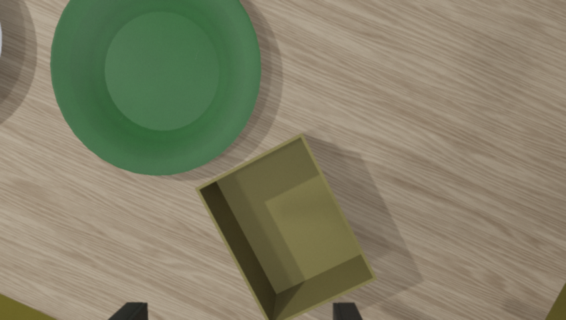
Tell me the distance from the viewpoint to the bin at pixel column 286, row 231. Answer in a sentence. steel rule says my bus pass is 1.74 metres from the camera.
It's about 0.316 metres away.
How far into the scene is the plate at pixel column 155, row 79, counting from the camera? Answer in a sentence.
That's 0.31 metres.
